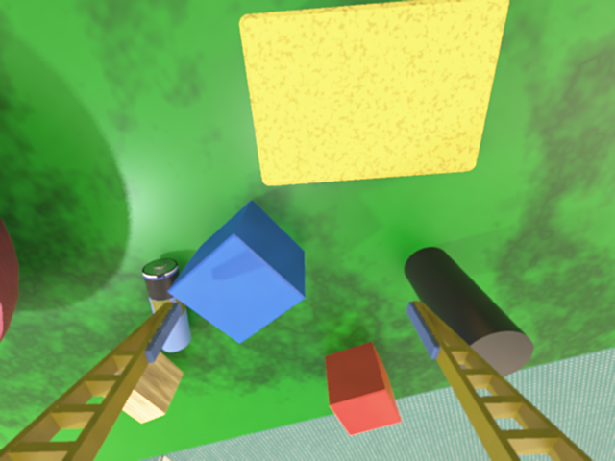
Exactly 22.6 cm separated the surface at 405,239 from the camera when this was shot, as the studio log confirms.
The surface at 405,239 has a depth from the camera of 22.6 cm.
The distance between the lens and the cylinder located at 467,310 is 16.3 cm.
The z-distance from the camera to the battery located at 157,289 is 21.2 cm.
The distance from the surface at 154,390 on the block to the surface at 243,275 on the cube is 19.3 cm.
